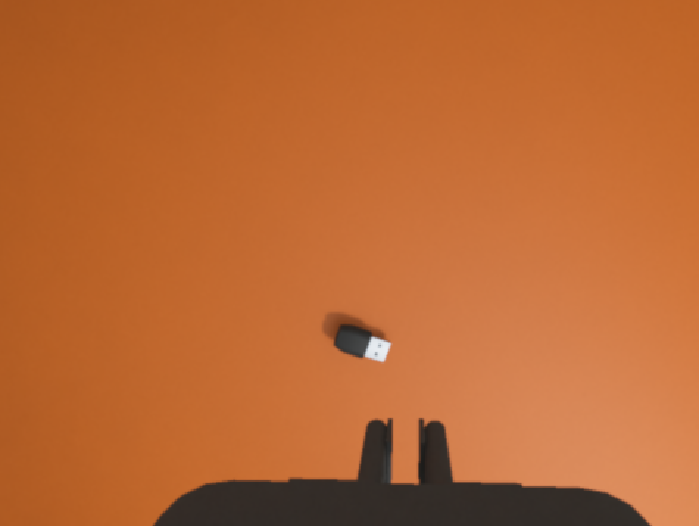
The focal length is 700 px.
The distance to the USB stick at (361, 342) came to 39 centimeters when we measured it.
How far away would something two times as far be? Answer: 78 centimeters
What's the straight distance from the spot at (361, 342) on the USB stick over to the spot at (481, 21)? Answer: 18.5 centimeters
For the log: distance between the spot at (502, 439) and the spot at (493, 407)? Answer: 2.3 centimeters
